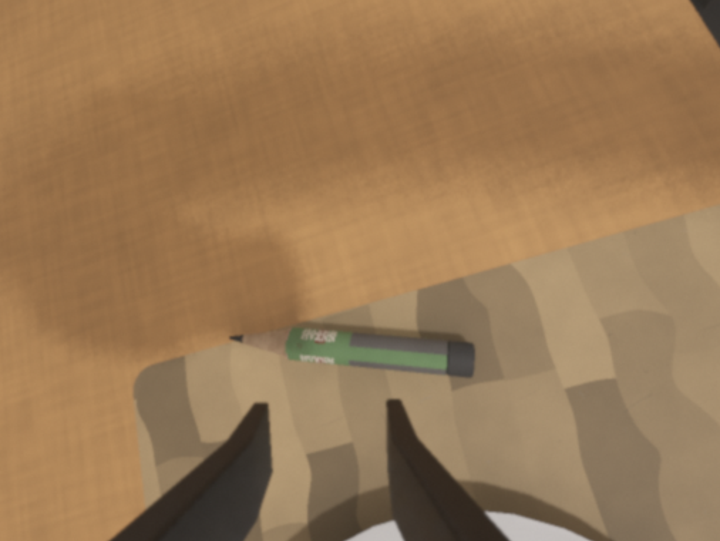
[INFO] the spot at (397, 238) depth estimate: 9.9 inches
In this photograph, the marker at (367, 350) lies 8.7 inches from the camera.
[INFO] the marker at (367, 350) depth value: 8.7 inches
